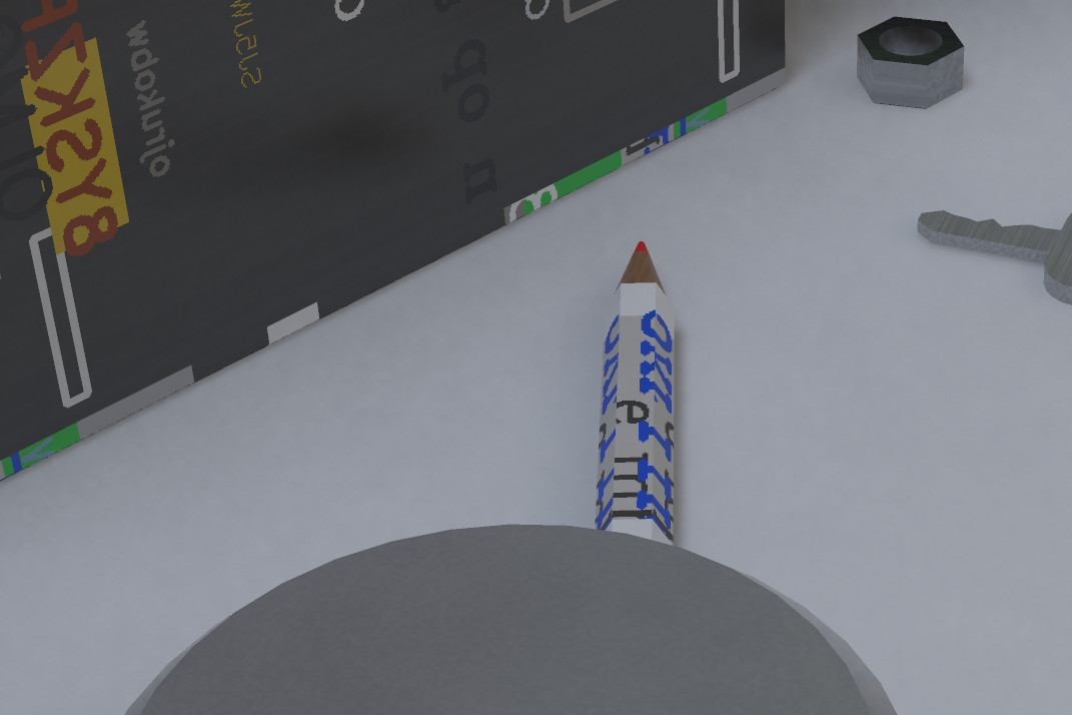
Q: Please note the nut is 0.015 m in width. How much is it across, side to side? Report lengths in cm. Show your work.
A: Actual size = 1.5 cm (as stated)
Answer: 1.5 cm
